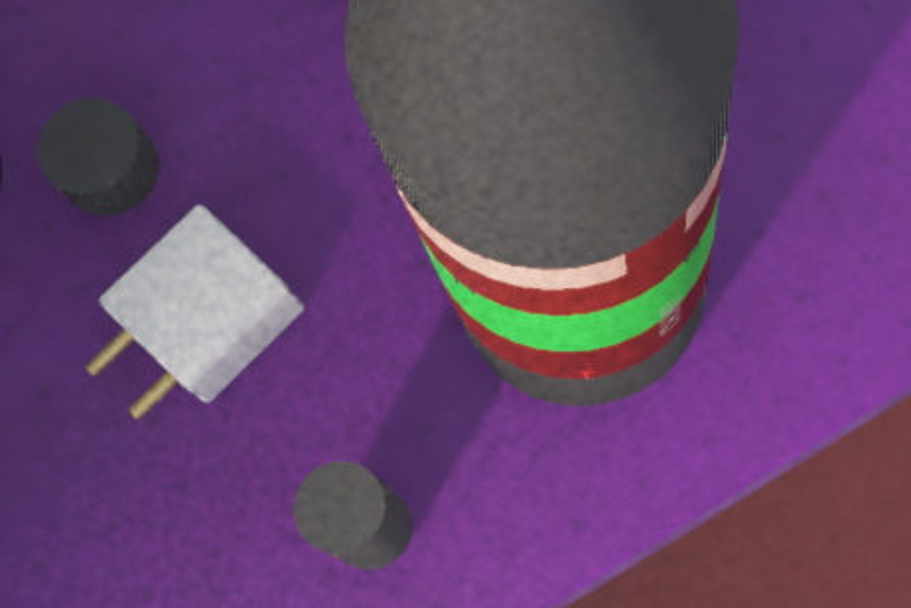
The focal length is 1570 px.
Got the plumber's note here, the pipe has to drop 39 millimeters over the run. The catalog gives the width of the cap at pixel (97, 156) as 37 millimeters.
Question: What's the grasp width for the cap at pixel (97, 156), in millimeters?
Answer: 37mm

